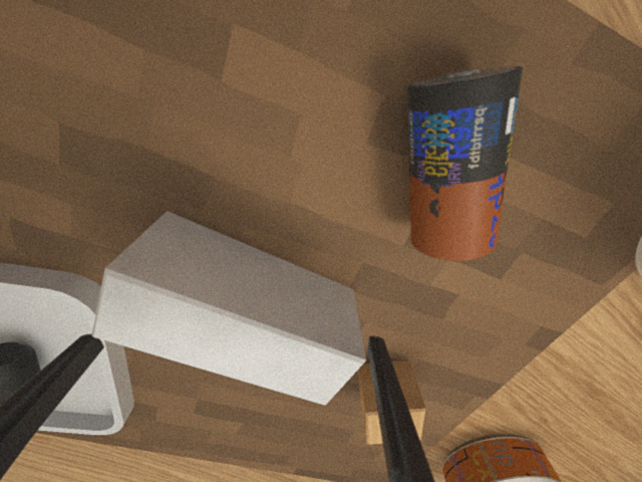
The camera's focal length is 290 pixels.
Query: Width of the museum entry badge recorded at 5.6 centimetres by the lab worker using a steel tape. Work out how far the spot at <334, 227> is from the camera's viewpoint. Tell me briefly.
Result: 13.7 centimetres, roughly.
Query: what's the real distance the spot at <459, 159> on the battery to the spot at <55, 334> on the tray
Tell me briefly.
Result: About 22.3 centimetres.
